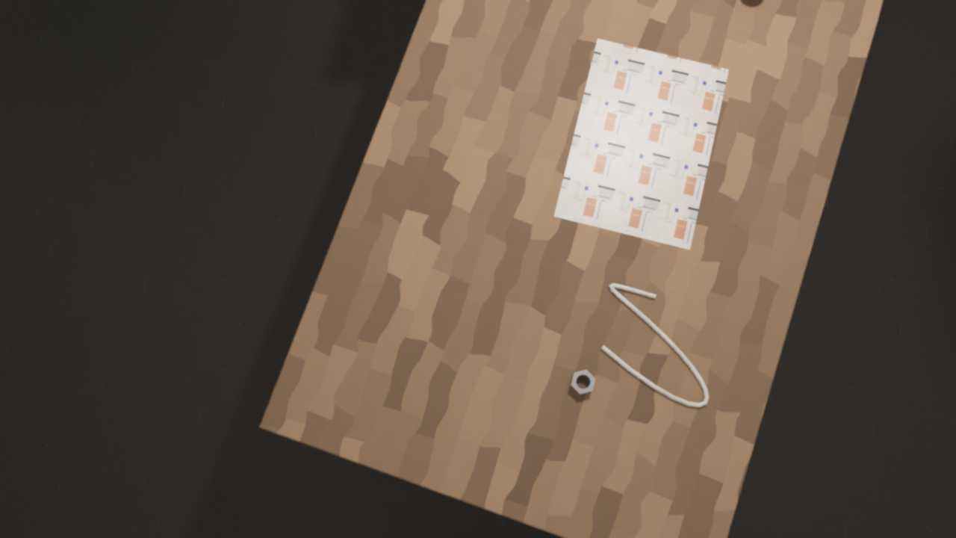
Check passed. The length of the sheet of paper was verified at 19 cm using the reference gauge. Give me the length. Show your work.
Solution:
Real size = 19.0 cm (as stated)
No estimate is needed, so the answer is 19.0 cm.
